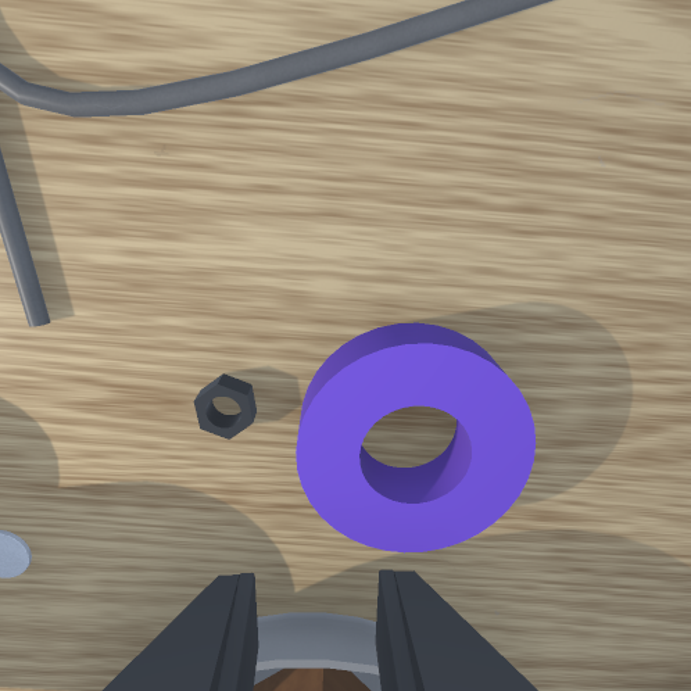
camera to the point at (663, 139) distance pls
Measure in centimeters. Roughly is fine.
13 cm
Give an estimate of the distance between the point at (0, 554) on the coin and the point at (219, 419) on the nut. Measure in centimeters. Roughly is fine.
10 cm
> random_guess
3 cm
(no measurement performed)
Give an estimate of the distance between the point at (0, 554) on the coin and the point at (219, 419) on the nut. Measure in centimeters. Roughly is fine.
10 cm
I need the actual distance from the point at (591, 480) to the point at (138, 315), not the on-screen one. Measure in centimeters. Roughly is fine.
16 cm
